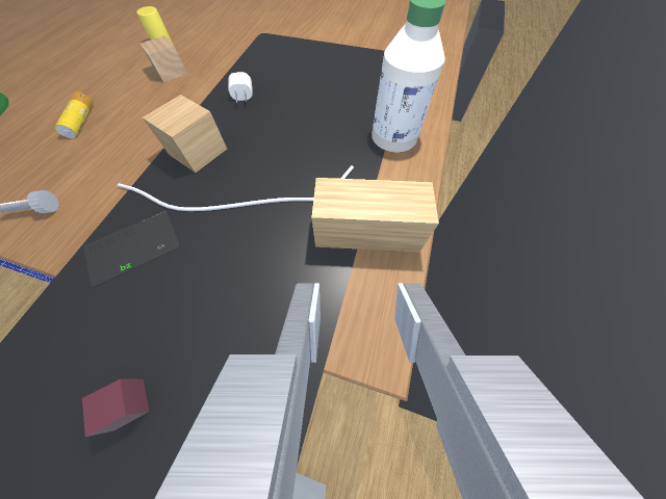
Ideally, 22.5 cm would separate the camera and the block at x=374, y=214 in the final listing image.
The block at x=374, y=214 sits 22 cm from the camera.
